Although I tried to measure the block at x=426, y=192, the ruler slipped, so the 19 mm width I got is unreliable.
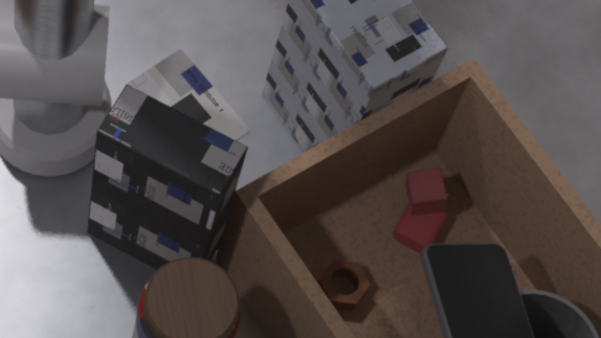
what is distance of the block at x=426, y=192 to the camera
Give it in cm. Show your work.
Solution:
True size ≈ 2.6 cm
Edges: (407, 194), (444, 189)
Apparent size = √((444 - 407)² + (194 - 189)²) = 37 px
Focal length ≈ 1680 px
Distance from the camera = focal length × true size / apparent size = 1680 × 2.6 / 37 = 118.1 cm
